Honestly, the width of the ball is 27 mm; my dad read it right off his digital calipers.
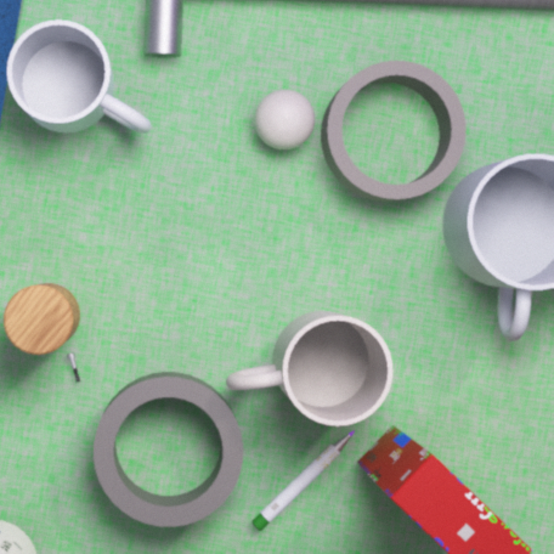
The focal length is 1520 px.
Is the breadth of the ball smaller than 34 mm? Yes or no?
Yes
